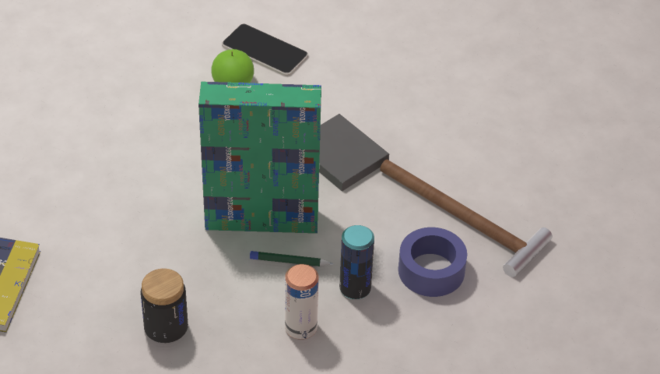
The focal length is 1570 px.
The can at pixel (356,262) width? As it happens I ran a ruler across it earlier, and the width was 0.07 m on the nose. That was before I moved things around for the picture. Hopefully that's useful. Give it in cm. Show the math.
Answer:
Physical span = 7.0 cm (given)
No estimate is needed, so the answer is 7.0 cm.
